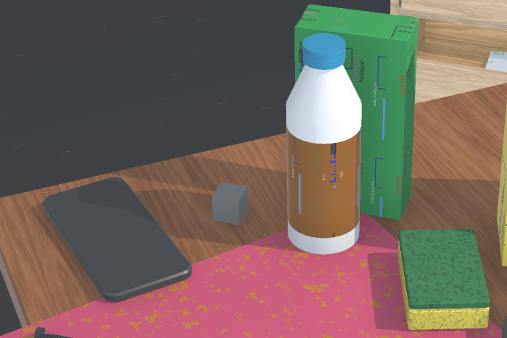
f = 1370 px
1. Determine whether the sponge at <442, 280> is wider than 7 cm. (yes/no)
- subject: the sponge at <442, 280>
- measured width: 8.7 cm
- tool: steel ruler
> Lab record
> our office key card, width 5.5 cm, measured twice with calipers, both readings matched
Yes
